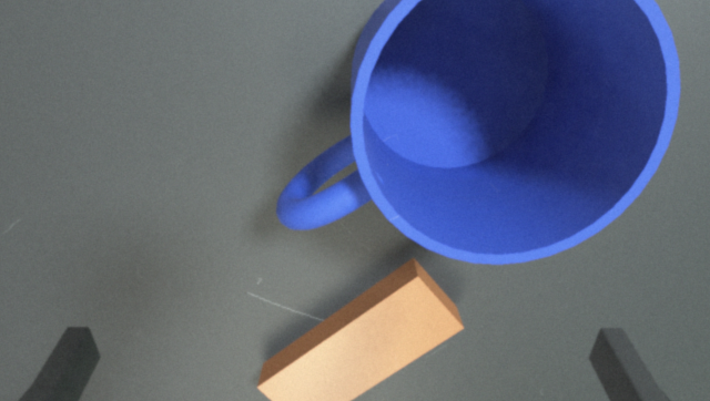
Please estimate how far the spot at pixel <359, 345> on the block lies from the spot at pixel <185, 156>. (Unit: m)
0.117 m
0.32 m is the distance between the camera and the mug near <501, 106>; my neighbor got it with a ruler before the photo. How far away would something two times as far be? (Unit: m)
0.64 m
